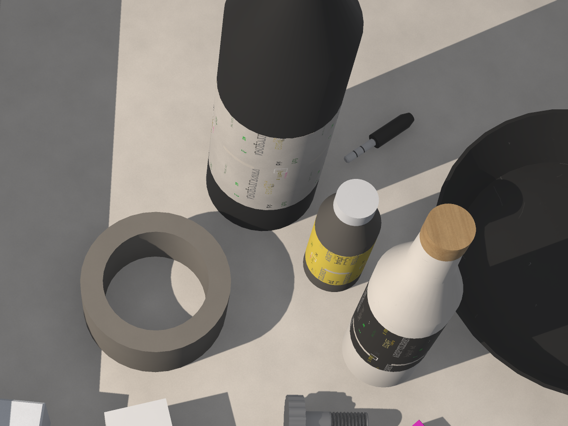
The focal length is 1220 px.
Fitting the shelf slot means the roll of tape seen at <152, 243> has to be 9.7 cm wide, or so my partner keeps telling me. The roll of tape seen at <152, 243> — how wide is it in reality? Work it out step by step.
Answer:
Distance from the camera ≈ 87.1 cm
Edge pixels: (81, 292), (230, 292)
Size in the image = 230 - 81 = 149 px
True size = distance from the camera × size in the image / focal length = 87.1 × 149 / 1220 = 10.6 cm
